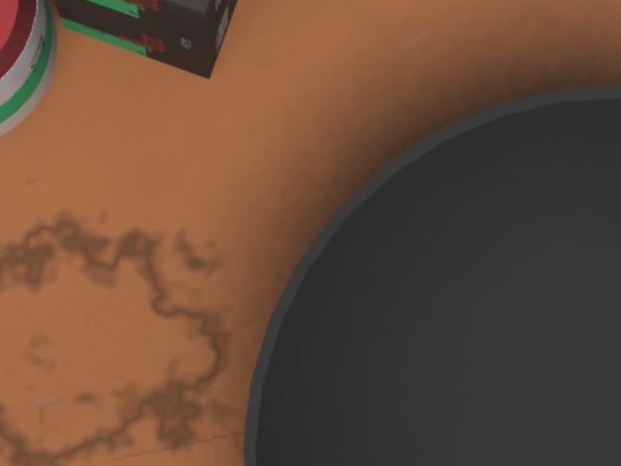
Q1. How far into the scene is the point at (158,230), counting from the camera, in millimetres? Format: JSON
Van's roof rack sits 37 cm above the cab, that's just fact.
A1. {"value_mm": 1199}

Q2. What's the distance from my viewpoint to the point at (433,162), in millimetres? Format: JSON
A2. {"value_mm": 1150}

